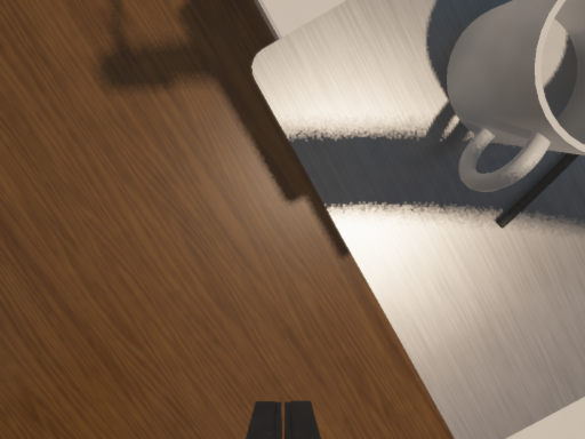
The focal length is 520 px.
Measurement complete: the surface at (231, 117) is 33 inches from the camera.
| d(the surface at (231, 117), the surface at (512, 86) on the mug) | 26.8 inches. |
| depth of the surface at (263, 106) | 33 inches. |
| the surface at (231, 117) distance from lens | 33 inches. |
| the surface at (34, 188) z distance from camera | 33.1 inches. |
